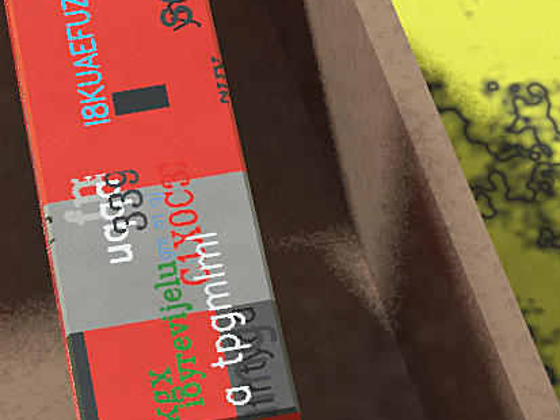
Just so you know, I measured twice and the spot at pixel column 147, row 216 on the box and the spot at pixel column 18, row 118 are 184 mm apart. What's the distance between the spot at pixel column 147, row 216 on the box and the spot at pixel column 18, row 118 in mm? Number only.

184

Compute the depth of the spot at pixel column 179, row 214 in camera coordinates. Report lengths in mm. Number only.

643

